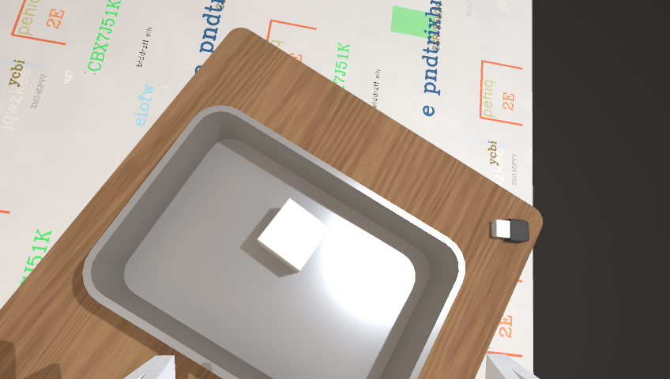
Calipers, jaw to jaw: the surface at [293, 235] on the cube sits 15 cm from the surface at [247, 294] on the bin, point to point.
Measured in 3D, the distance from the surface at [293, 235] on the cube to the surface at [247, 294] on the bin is 15 cm.
